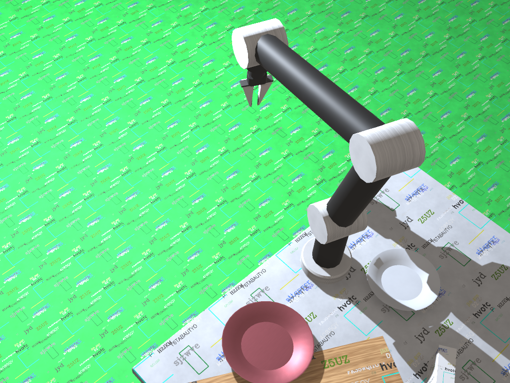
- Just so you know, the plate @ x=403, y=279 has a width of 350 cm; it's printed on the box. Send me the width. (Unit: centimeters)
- I think there's been a mix-up: it looks like 18 cm, not 350 cm.
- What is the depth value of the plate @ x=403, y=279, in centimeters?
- 180 cm
